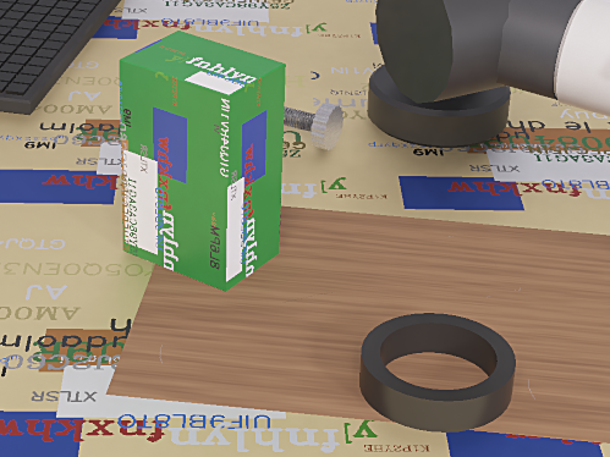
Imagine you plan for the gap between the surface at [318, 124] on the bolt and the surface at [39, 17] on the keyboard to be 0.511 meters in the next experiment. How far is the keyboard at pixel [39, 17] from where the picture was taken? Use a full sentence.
The distance between the lens and the keyboard at pixel [39, 17] is 1.498 meters.
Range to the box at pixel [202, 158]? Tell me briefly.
The box at pixel [202, 158] sits 1.083 meters from the camera.
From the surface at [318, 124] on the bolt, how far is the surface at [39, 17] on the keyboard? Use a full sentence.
As the crow flies, the surface at [318, 124] on the bolt to the surface at [39, 17] on the keyboard is 0.346 meters.
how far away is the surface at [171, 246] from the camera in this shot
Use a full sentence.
The camera sees the surface at [171, 246] at a depth of 1.135 meters.
